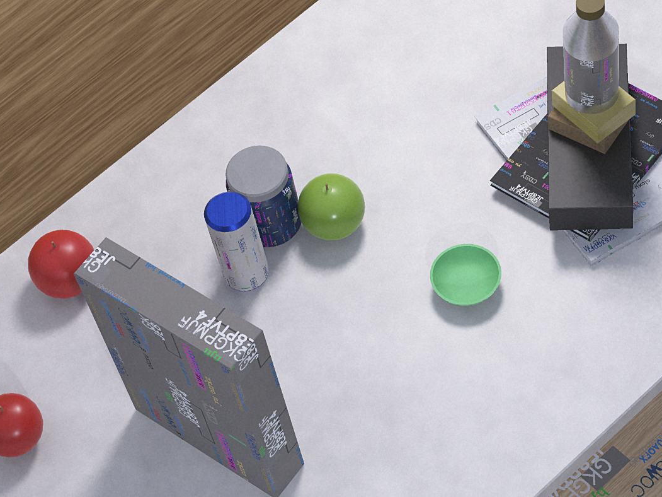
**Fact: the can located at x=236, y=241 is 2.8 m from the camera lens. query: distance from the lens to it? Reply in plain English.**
It's 2.8 m.

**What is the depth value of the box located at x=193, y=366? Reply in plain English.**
Depth: 2.5 m.

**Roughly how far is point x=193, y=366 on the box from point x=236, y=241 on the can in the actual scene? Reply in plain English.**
Straight line: 0.4 m.

